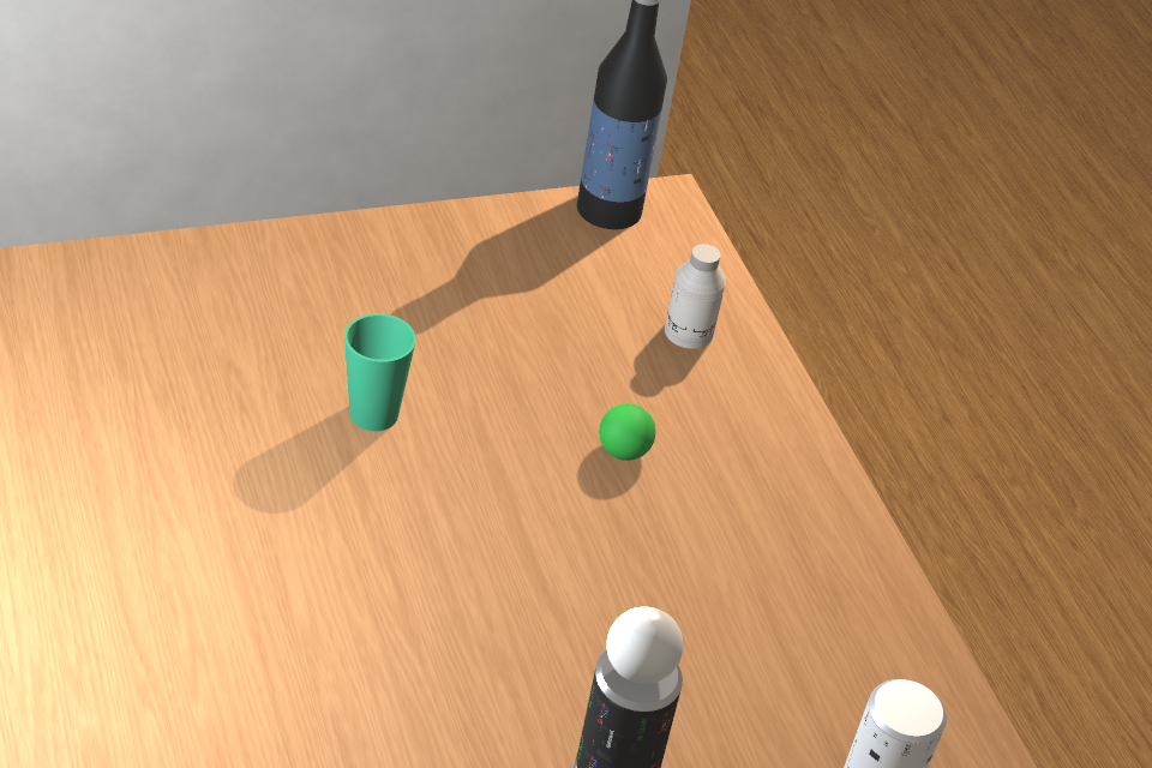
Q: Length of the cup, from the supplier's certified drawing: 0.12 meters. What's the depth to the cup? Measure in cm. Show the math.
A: True size: about 12.0 cm, as given
Edge pixels: (380, 313), (380, 430)
Apparent size = 430 - 313 = 117 px
Focal length: about 1990 px
Depth = focal length * true size / apparent size = 1990 * 12.0 / 117 = 204.1 cm
